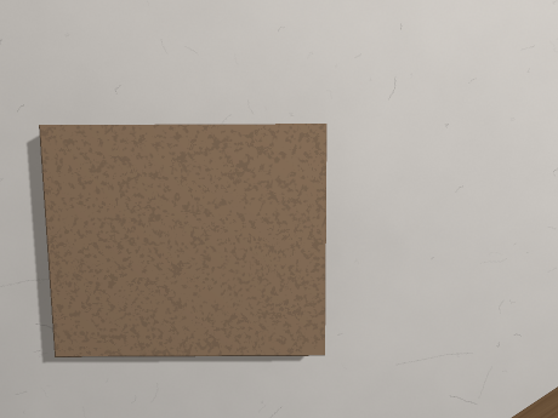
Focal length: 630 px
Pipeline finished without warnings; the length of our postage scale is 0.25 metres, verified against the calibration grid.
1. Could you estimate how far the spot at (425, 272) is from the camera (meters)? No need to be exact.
about 0.29 metres
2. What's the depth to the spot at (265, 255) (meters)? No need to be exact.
about 0.27 metres
